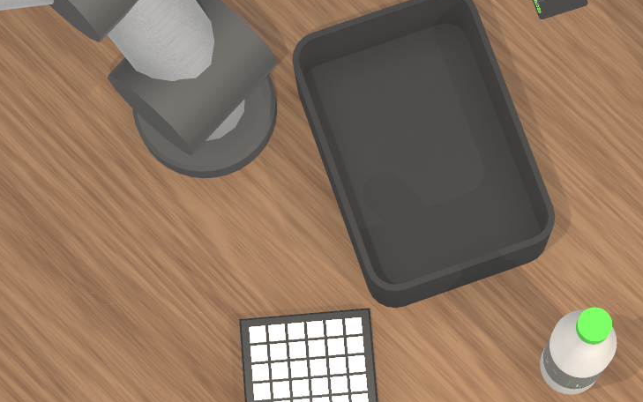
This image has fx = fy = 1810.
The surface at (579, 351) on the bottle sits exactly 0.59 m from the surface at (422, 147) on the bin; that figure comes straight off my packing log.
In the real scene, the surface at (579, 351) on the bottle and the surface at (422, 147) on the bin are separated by 0.59 m, point to point.
